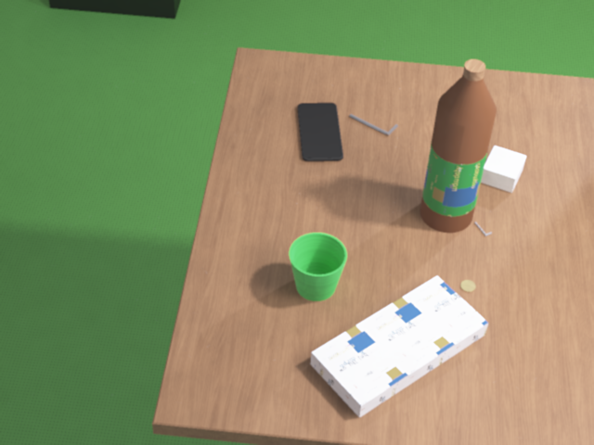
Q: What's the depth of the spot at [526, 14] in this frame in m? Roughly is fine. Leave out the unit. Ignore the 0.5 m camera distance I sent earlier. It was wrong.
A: 3.7
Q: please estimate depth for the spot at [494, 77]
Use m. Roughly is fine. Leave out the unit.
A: 2
